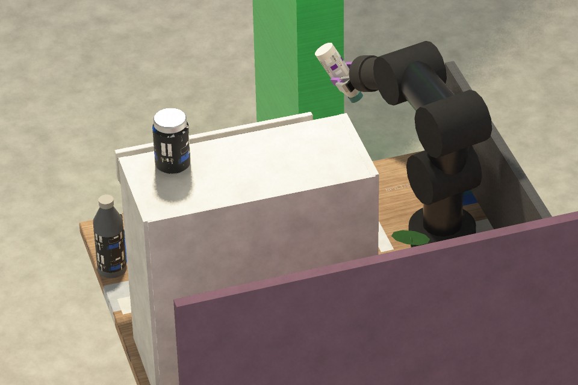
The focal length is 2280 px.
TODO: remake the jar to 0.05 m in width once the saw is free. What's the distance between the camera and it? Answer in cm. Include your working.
Actual size ~ 6.4 cm
Edge pixels: (153, 142), (189, 140)
Size in pixels = sqrt((189 - 153)**2 + (142 - 140)**2) = 36 px
Distance = focal length * actual size / size in pixels = 2280 * 6.4 / 36 = 405.3 cm
